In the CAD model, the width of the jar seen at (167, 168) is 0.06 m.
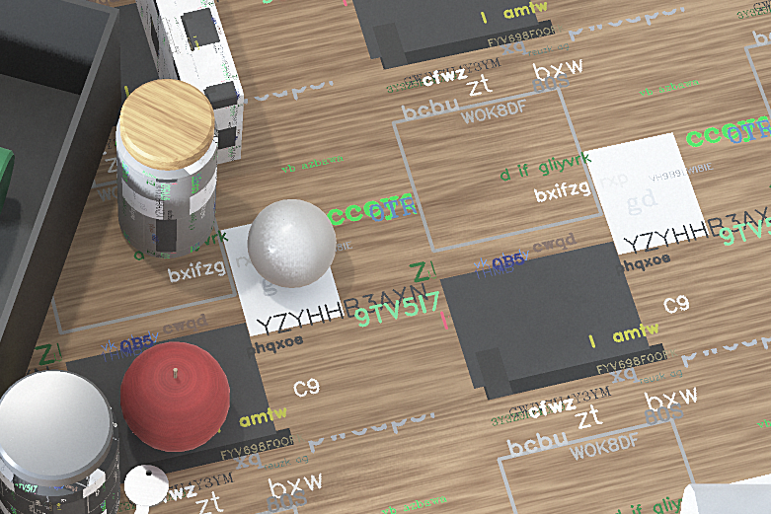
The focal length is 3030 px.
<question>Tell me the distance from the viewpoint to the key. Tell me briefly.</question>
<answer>The depth is 1.83 m.</answer>
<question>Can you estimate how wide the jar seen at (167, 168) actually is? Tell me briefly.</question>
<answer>It's 0.06 m.</answer>
